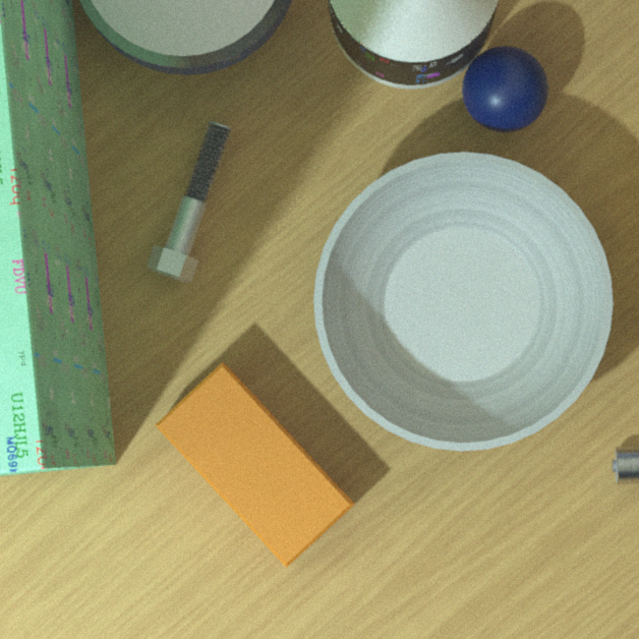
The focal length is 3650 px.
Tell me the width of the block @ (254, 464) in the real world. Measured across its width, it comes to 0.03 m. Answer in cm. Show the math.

Physical size = 3.0 cm (from the question)
So the width is 3.0 cm.
